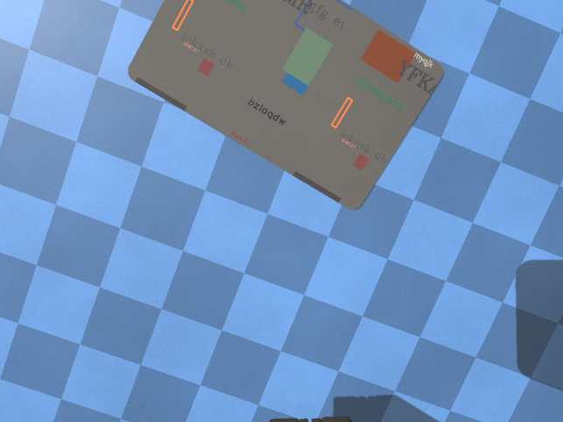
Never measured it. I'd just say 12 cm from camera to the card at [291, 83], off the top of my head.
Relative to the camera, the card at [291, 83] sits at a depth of 16 cm.
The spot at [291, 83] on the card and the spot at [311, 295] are 7 cm apart.
